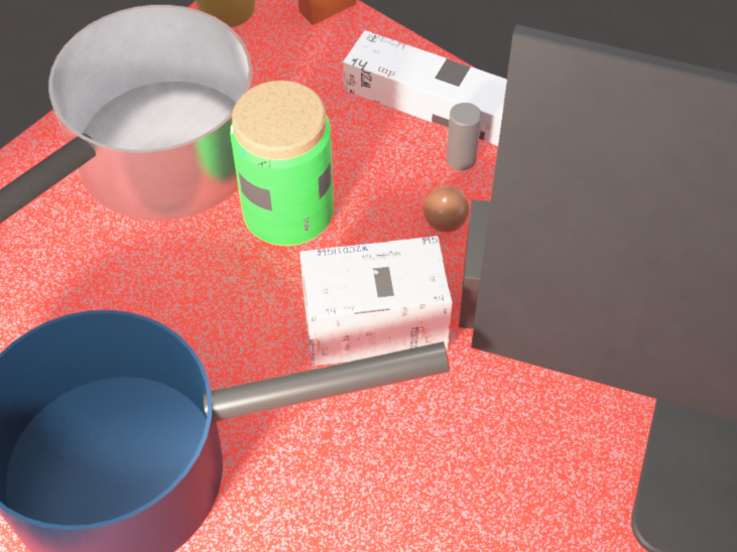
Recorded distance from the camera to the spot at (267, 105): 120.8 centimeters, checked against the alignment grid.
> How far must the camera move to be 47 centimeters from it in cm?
73.8 centimeters
